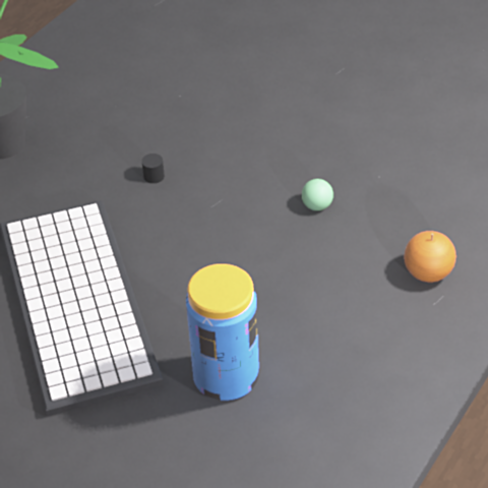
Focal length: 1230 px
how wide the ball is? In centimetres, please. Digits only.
4
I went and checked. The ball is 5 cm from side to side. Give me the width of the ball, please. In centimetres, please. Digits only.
5
